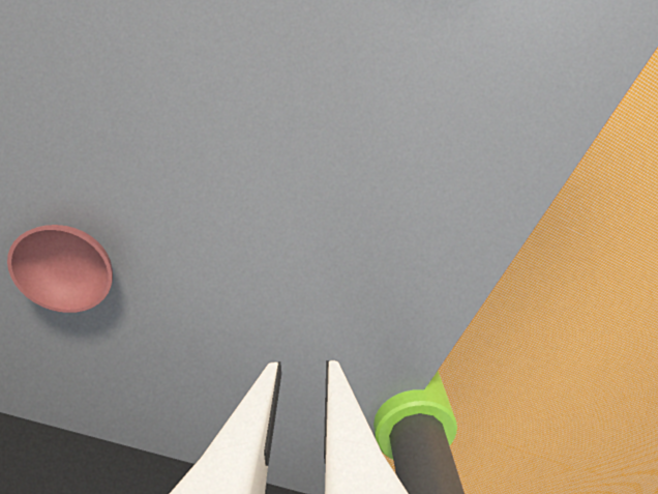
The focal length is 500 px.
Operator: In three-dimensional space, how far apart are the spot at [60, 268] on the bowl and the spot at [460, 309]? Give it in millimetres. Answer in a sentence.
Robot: The Euclidean distance from the spot at [60, 268] on the bowl to the spot at [460, 309] measures 370 millimetres.
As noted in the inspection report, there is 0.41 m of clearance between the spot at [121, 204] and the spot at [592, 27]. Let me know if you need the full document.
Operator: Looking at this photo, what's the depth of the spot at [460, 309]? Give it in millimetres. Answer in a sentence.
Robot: The spot at [460, 309] is at a depth of 490 millimetres.
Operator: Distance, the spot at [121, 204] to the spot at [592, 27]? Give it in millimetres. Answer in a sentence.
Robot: A string stretched from the spot at [121, 204] to the spot at [592, 27] would measure 410 millimetres.
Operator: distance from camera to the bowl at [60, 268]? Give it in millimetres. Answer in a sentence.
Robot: Seen from the camera, the bowl at [60, 268] lies at a depth of 452 millimetres.
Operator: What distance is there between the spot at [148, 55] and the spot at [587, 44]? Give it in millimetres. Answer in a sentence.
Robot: The 3D distance between the spot at [148, 55] and the spot at [587, 44] comes to 343 millimetres.
